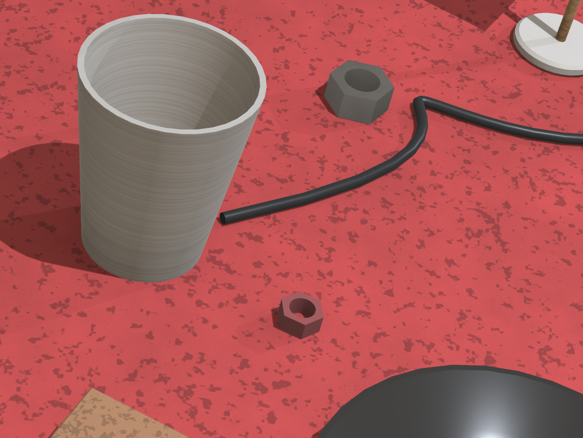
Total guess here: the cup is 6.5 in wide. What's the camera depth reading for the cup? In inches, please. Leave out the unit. 28.3
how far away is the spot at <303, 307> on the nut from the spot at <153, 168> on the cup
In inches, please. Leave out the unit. 4.5
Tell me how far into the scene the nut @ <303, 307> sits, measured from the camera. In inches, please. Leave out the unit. 30.8
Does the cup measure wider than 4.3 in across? no
